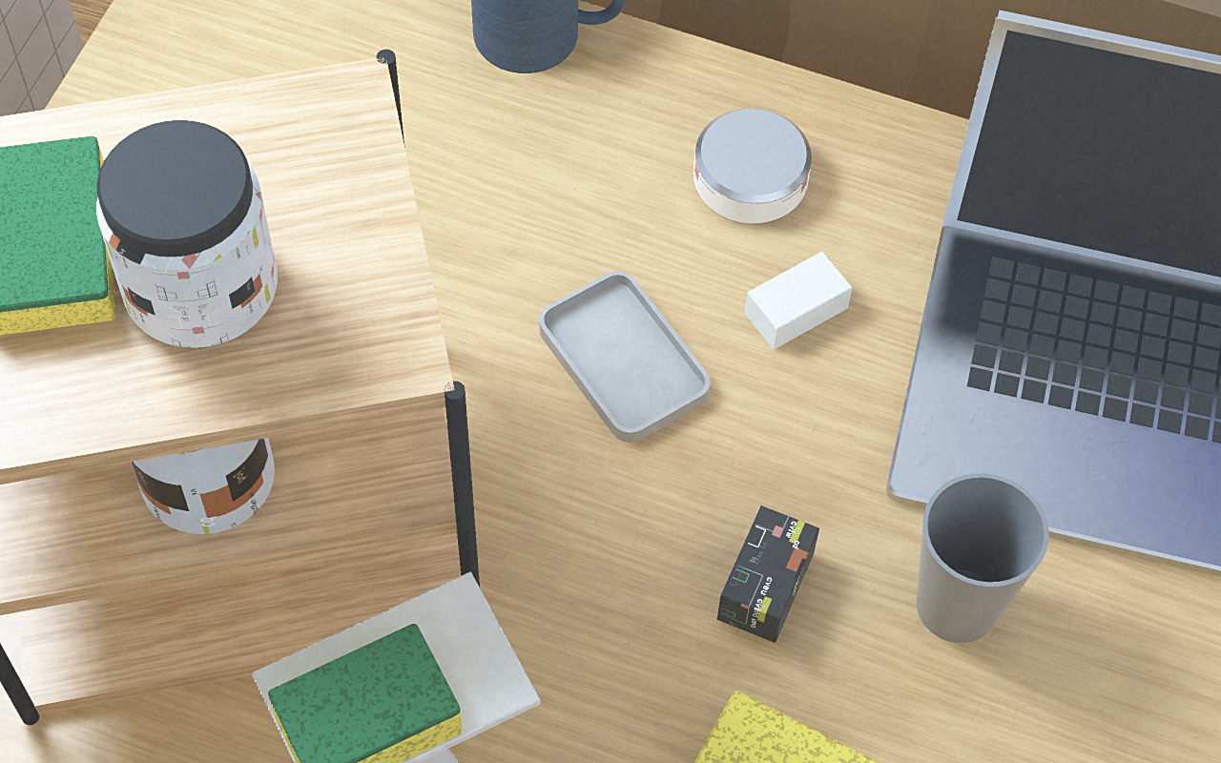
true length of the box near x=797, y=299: 0.07 metres
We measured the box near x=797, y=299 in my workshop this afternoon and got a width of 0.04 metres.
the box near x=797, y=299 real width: 0.04 metres
